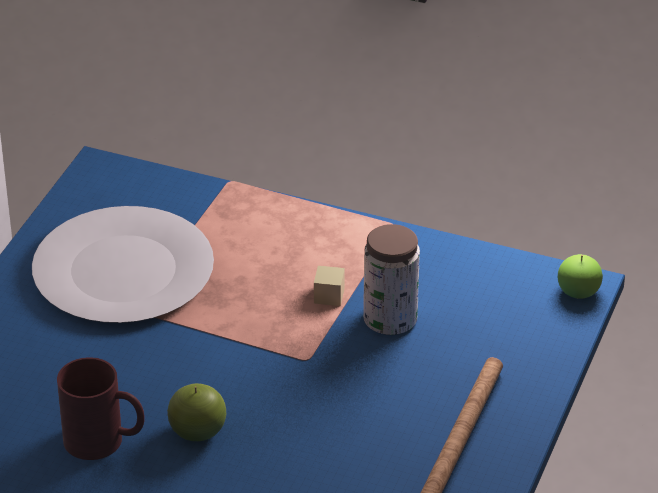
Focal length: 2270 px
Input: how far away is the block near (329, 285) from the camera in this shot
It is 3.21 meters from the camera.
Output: 3.21 meters.
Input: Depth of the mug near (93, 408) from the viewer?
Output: 2.94 meters.
